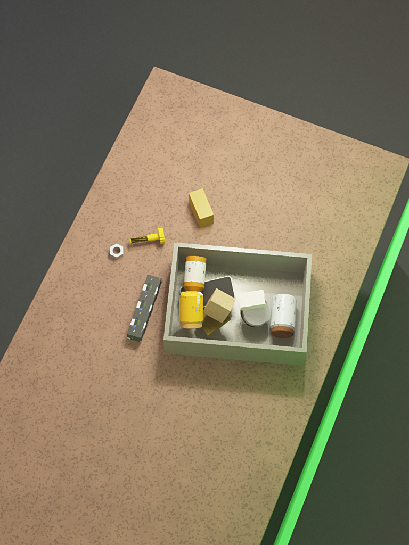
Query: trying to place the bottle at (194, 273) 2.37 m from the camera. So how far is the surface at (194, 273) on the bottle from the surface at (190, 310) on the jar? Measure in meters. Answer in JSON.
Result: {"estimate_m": 0.12}
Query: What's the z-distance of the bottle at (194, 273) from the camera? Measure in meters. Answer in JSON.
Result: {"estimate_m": 3.04}
